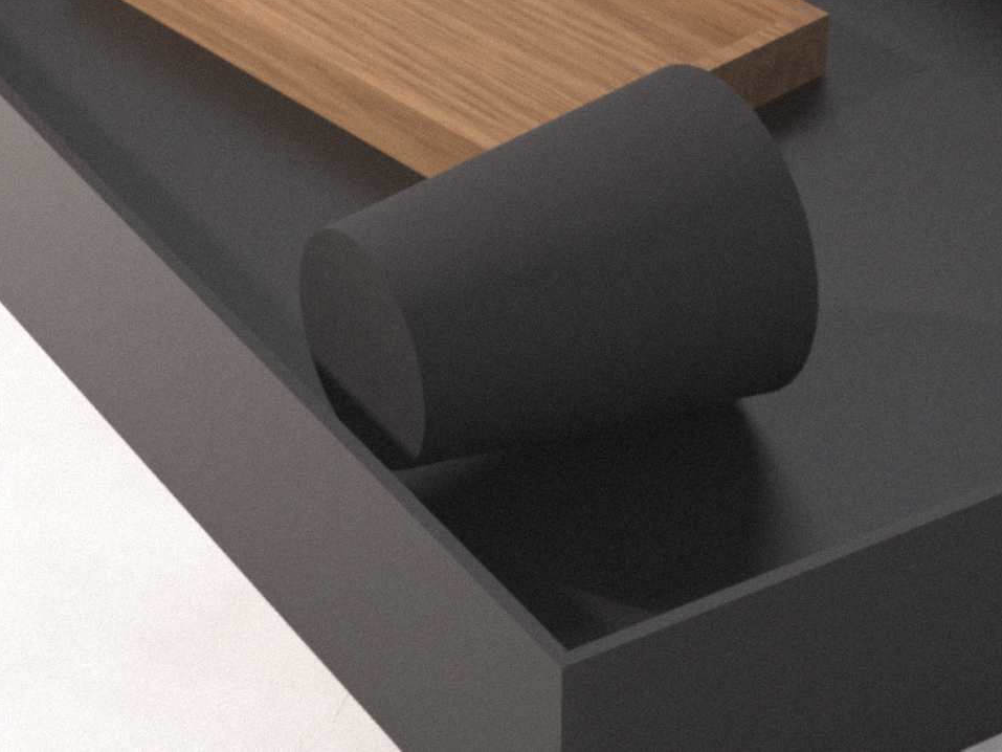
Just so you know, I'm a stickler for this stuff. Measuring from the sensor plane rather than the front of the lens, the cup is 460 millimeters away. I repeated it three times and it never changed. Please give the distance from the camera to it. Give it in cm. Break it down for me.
Distance = 46.0 cm (as stated)
No estimate is needed, so the answer is 46.0 cm.
